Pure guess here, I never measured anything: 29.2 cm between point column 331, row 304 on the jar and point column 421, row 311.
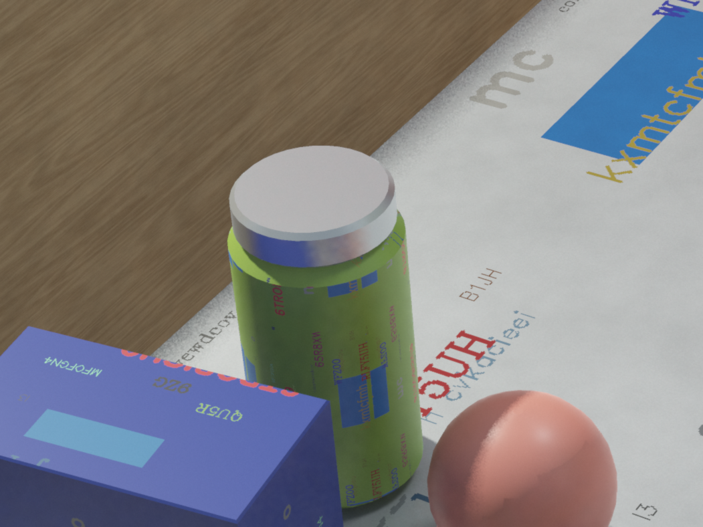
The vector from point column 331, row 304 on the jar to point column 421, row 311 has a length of 16.1 cm.
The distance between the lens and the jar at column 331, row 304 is 85.4 cm.
